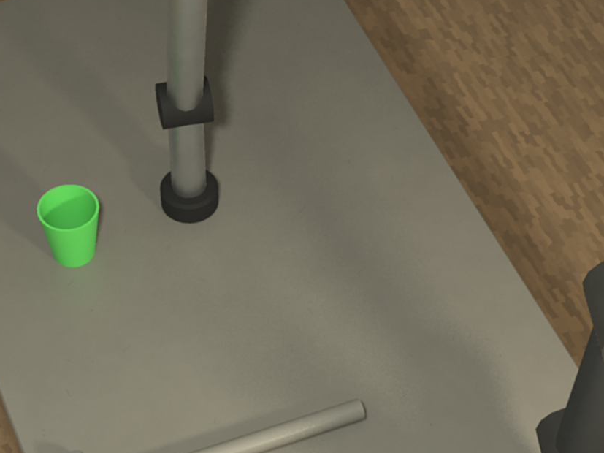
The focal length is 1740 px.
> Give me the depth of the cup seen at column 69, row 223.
approximately 2.14 m
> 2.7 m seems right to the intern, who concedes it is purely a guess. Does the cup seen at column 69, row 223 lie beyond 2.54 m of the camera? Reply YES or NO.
NO
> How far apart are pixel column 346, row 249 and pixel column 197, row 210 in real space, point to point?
approximately 0.19 m
